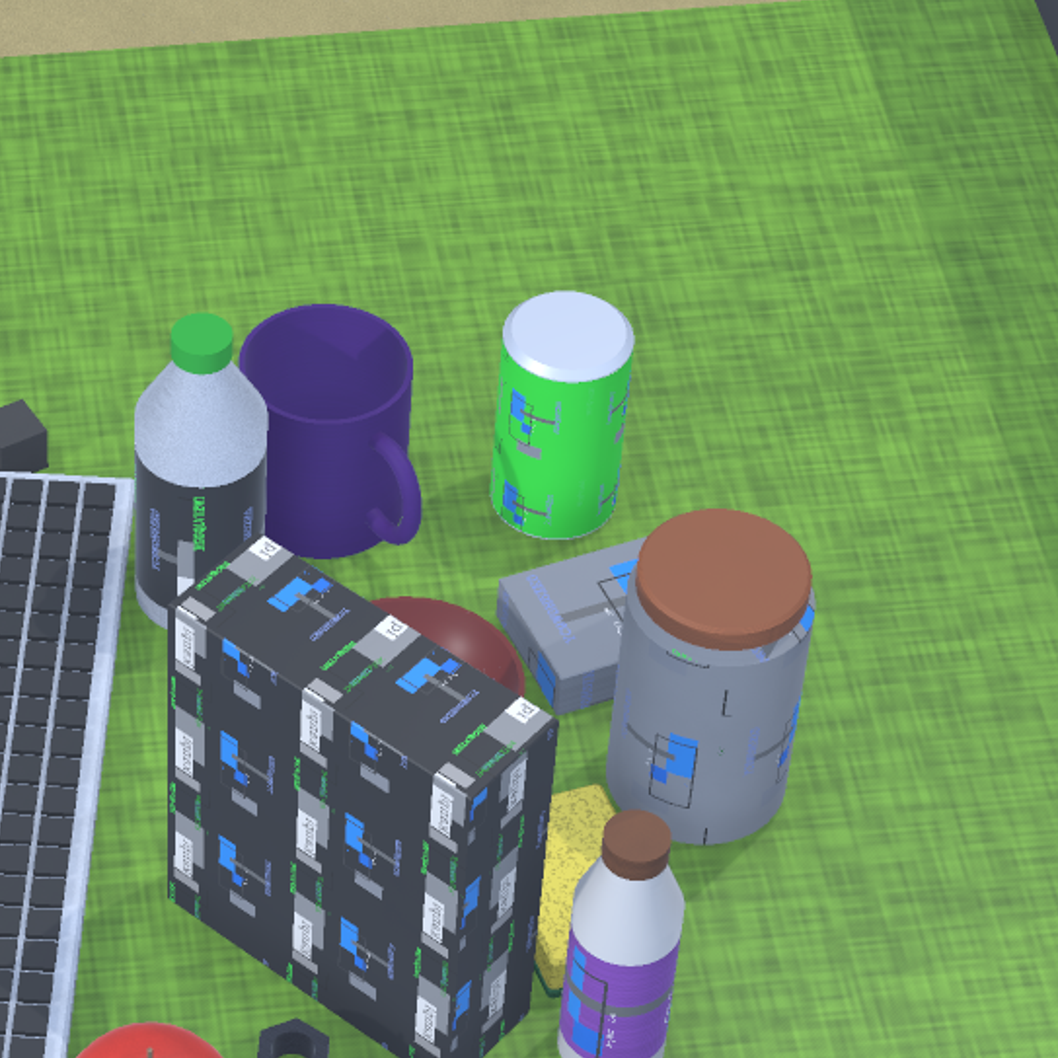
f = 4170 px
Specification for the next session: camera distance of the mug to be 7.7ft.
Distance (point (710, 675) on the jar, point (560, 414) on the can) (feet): 0.7
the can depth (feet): 6.9
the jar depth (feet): 6.3
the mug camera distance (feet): 6.9
